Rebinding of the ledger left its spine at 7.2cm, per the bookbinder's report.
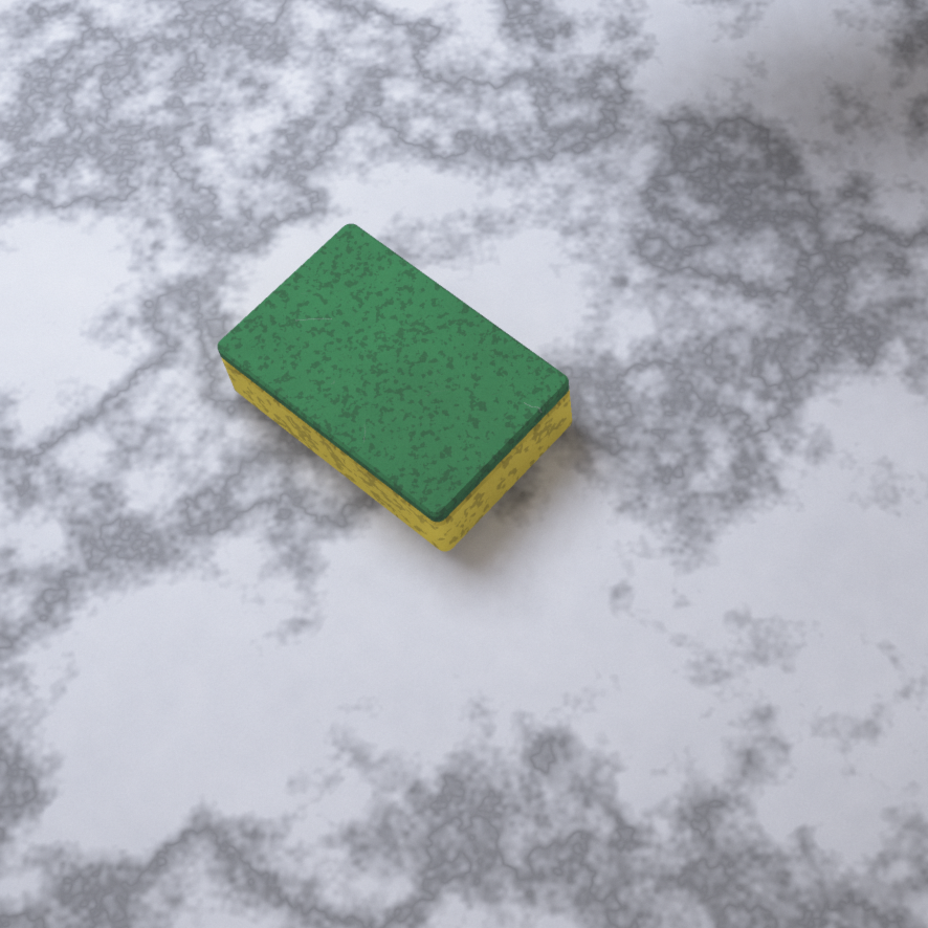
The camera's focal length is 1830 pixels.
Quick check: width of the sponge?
roughly 7cm

